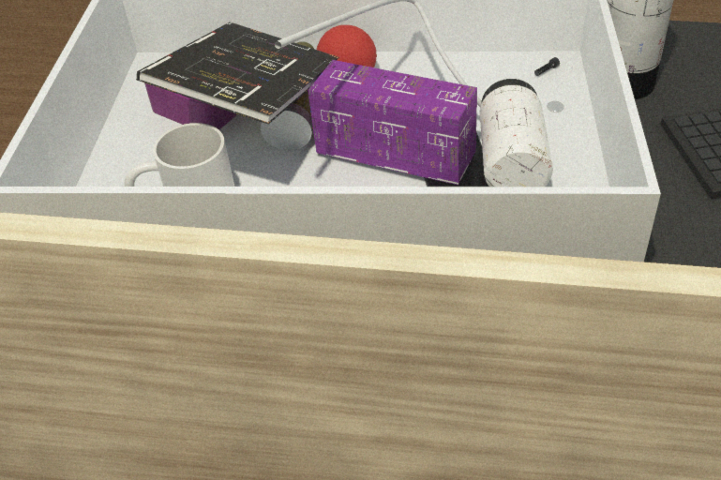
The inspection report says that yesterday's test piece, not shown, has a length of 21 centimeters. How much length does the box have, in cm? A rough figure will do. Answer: Roughly 18 centimeters at its longest.
